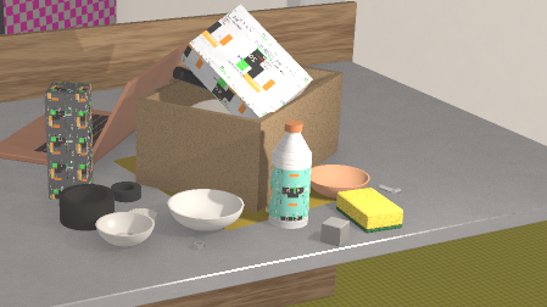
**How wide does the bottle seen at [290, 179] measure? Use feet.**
0.2

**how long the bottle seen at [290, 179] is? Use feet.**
0.6

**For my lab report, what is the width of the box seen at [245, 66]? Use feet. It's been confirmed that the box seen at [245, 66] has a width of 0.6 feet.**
0.6

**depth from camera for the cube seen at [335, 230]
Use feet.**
5.2

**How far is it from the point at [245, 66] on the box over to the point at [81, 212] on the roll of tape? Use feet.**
1.3

